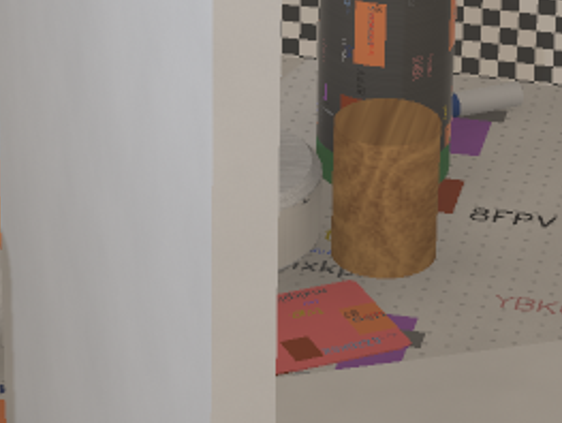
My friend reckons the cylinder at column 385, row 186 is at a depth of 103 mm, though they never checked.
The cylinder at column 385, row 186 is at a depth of 1269 mm.
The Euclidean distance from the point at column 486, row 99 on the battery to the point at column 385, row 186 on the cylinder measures 154 mm.
